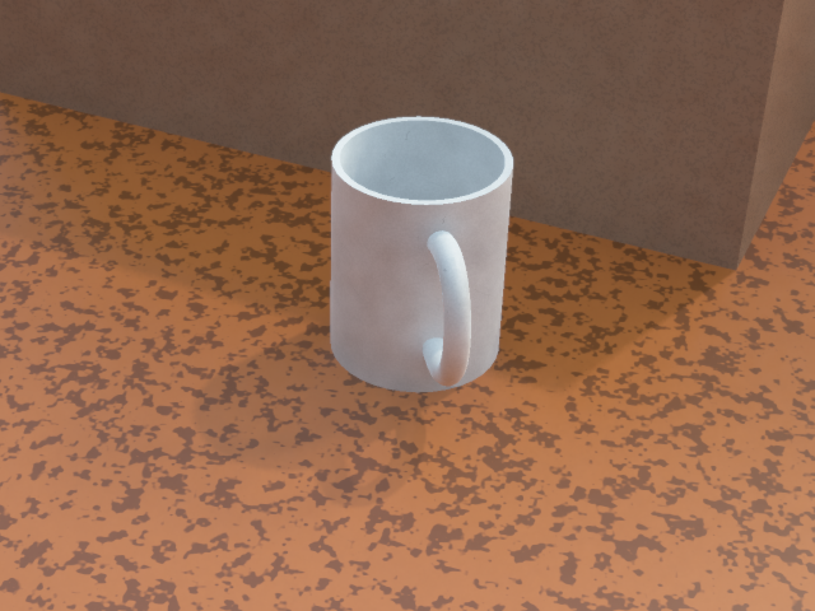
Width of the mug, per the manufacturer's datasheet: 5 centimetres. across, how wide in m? 0.05
